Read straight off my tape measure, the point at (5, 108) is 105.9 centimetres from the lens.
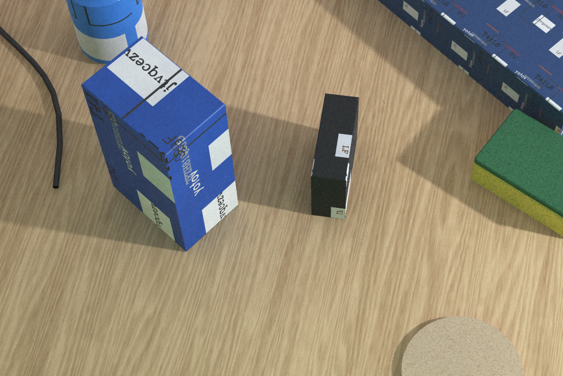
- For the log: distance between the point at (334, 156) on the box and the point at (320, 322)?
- 13.6 centimetres
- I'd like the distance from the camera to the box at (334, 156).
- 94.6 centimetres
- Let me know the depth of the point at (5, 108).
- 105.9 centimetres
